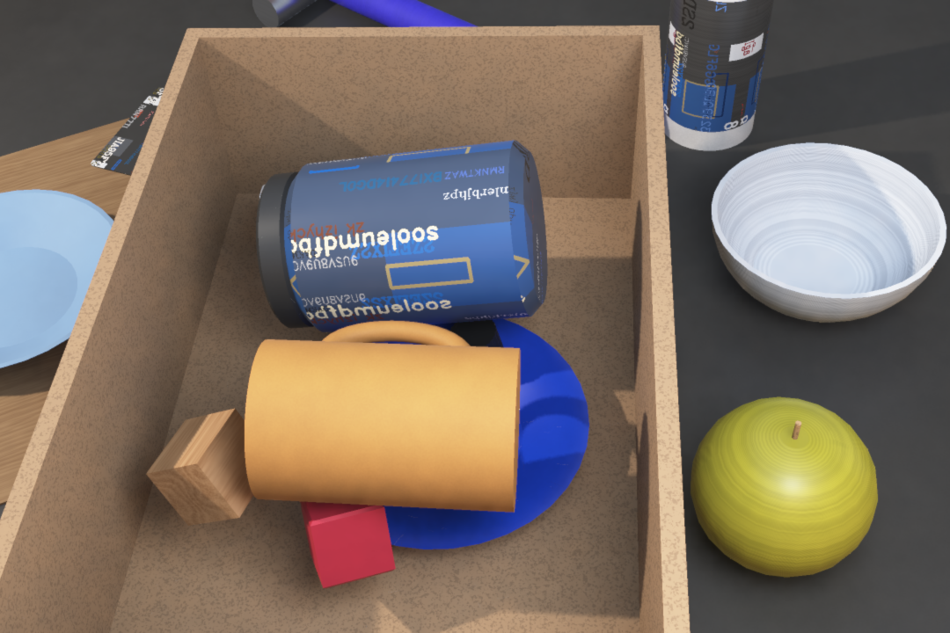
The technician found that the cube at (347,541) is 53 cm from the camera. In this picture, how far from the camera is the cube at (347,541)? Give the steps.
Distance from the camera ≈ 53.0 cm (your figure)
There's nothing to calculate: the depth is 53.0 cm.
